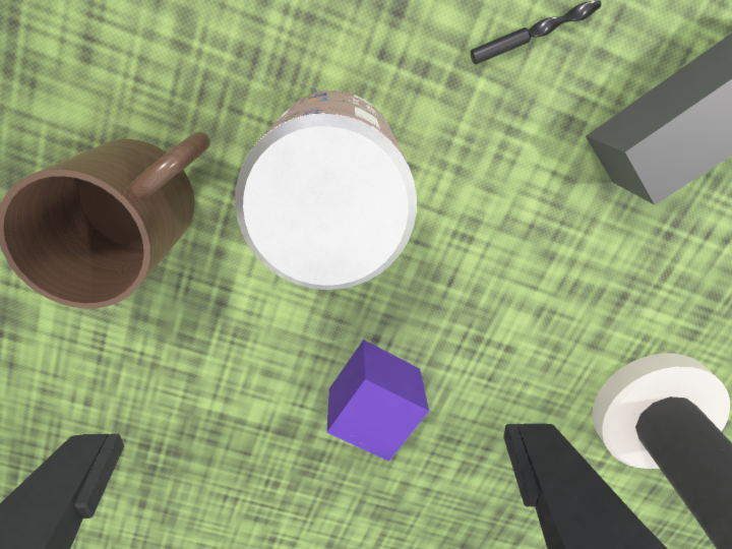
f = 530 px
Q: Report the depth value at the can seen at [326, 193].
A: 211 mm
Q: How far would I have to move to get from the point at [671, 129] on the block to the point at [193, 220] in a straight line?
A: 268 mm
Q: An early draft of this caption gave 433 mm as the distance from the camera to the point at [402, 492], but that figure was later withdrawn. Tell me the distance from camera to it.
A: 423 mm
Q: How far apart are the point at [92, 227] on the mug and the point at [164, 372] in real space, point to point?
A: 112 mm
